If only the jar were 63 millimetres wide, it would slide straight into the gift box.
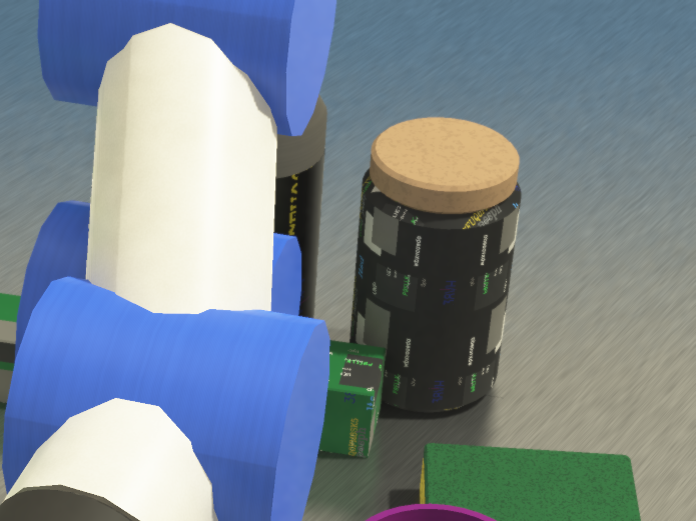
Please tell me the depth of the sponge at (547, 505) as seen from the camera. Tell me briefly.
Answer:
It's roughly 856 millimetres from the lens.
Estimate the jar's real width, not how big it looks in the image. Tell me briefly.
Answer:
Around 72 millimetres across.
